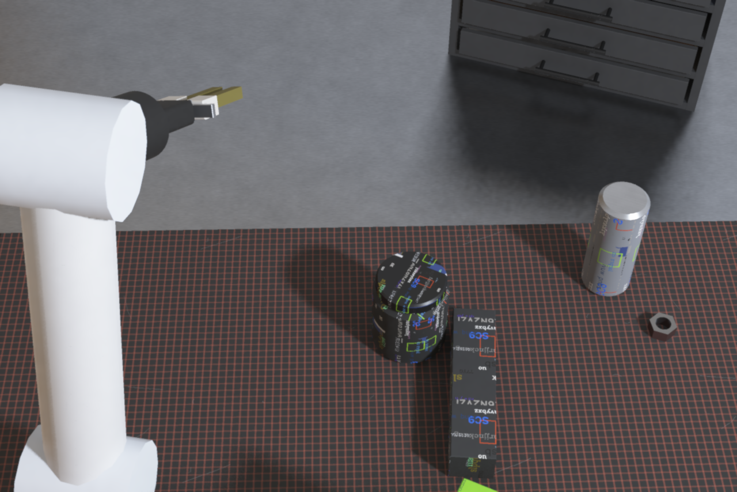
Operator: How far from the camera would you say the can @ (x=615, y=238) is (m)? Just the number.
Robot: 1.27
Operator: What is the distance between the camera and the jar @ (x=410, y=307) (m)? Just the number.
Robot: 1.21
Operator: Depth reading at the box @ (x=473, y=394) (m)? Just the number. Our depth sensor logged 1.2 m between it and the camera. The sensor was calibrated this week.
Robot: 1.2
